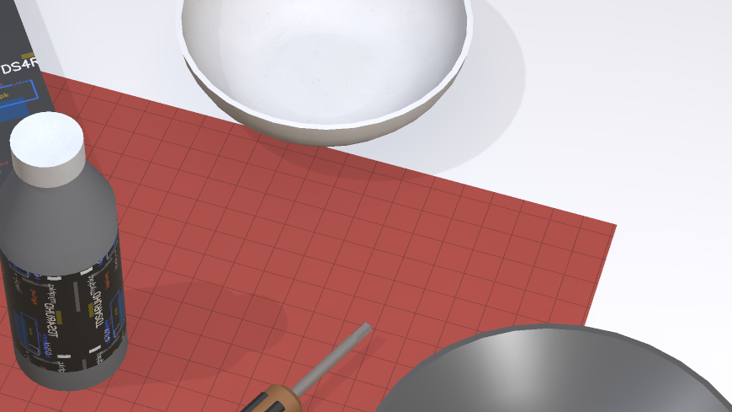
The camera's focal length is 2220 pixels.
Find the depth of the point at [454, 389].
98.8 cm
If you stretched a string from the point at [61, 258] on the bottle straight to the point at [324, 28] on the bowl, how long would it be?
26.6 cm
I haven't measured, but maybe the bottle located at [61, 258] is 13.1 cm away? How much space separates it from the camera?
92.5 cm
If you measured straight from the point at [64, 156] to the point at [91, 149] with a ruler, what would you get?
19.1 cm
